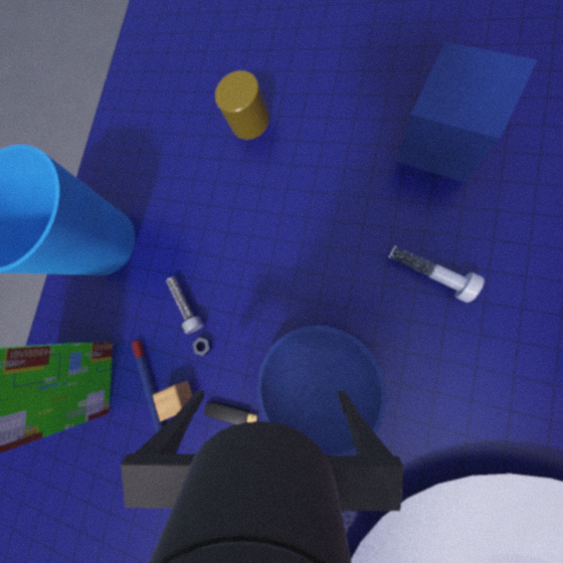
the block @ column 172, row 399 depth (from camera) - 21.3 cm
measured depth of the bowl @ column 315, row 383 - 20.8 cm
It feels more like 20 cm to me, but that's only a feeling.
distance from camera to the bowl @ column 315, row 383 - 20.8 cm
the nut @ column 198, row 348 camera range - 23.3 cm
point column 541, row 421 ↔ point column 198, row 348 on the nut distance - 23.8 cm
